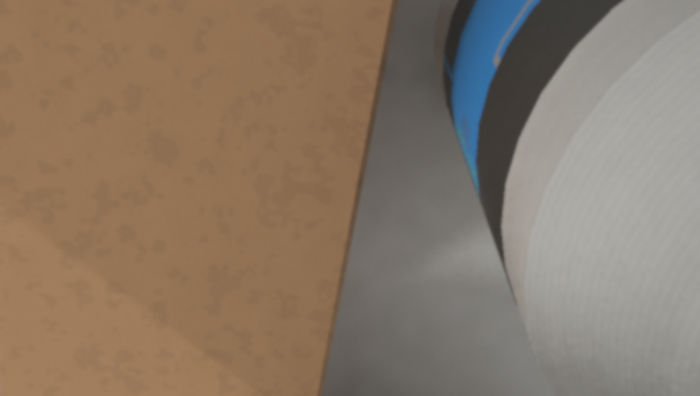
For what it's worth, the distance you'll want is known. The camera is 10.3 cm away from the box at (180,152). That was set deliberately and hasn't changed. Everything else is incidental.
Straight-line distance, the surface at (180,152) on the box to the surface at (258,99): 1.3 cm.
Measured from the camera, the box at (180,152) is 10.3 cm away.
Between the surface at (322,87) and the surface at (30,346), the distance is 6 cm.
